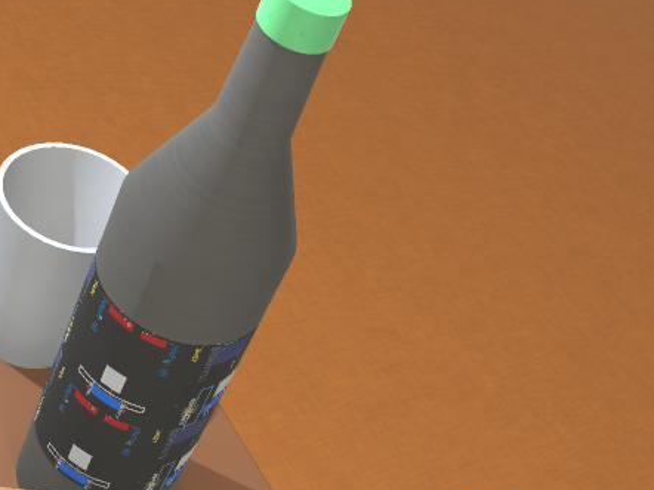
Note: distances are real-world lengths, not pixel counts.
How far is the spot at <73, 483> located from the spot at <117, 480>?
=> 22 millimeters
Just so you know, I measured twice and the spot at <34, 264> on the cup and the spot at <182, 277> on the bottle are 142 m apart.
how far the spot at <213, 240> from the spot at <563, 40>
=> 2171 millimeters
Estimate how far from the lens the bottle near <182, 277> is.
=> 502 millimeters
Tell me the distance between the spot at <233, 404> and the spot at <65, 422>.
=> 1005 millimeters
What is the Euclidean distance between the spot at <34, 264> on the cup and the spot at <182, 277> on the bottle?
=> About 142 millimeters, going by the photo. Is 142 m a typo?
